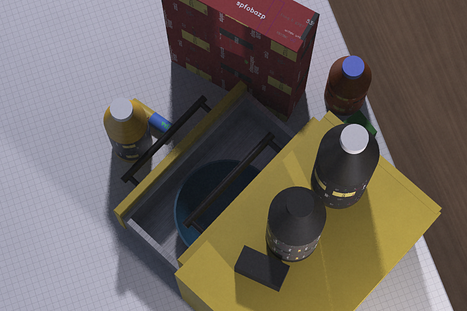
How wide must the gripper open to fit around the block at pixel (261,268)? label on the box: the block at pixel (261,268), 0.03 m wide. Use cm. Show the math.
Real span = 3.0 cm (your figure)
Answer: 3.0 cm
